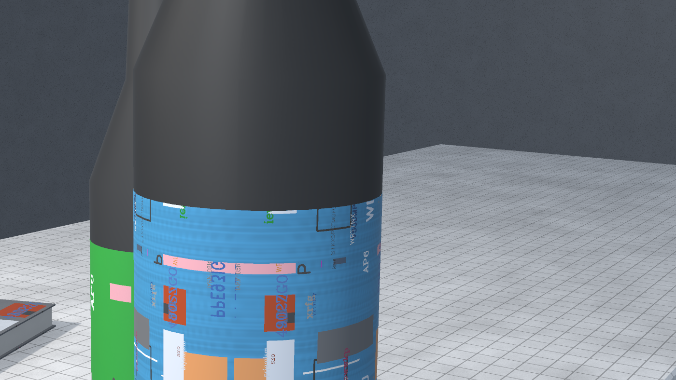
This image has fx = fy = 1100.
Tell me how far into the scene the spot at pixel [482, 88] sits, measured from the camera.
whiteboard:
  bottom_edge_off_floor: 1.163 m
Approximately 3.65 m.

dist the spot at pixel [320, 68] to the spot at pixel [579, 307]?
Approximately 0.526 m.

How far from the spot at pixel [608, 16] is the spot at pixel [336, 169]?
Approximately 3.326 m.

